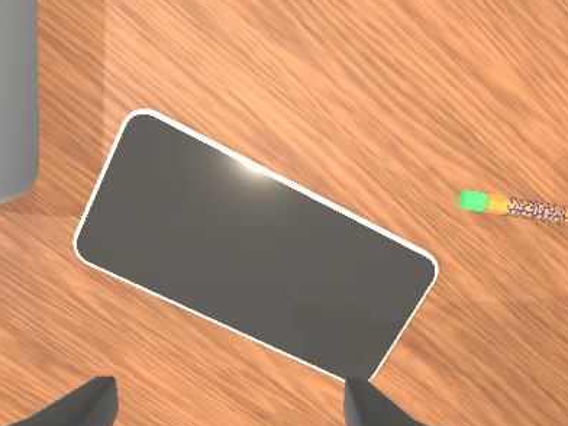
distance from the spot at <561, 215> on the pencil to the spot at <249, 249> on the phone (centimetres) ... 14.3
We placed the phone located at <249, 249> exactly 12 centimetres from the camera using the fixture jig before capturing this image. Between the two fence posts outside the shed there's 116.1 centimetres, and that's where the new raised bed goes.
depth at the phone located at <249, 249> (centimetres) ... 12
